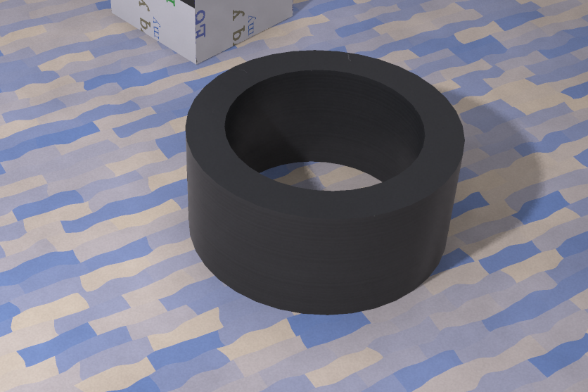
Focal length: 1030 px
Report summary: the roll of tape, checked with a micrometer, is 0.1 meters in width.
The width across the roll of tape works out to 0.1 meters.
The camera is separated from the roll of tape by 0.352 meters.
